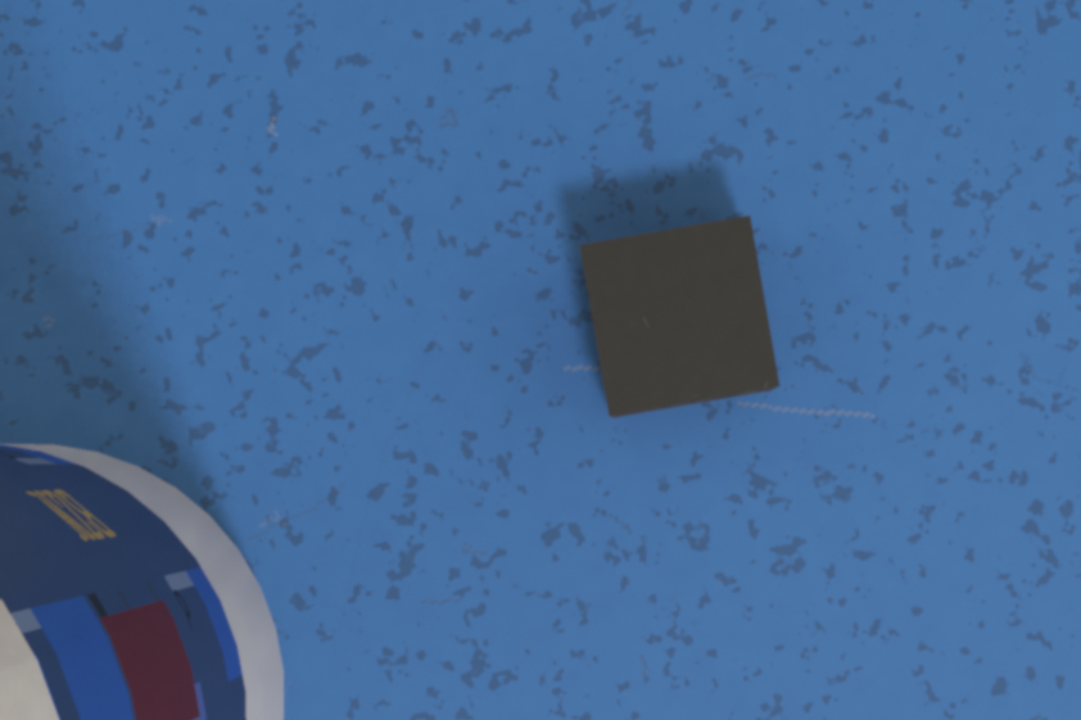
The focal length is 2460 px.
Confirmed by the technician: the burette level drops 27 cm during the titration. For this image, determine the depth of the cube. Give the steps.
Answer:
True size ≈ 2.8 cm
Edge pixels: (594, 331), (764, 302)
Size in the image = √((764 − 594)² + (331 − 302)²) = 172 px
Depth = focal length × true size ÷ size in the image = 2460 × 2.8 ÷ 172 = 40.0 cm
